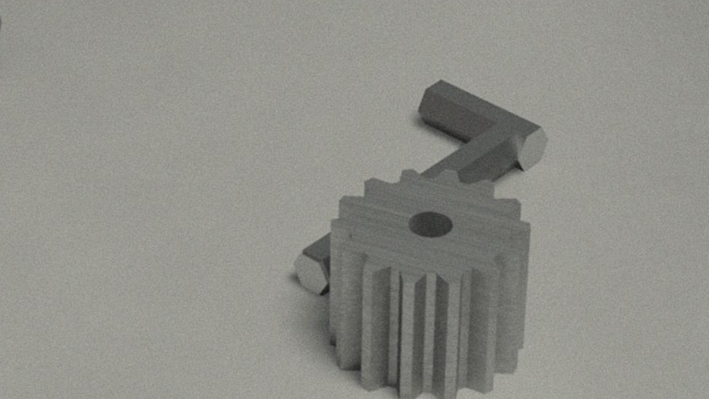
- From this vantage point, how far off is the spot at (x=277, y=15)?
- 50 centimeters
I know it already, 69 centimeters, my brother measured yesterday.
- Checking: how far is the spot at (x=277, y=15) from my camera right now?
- 69 centimeters
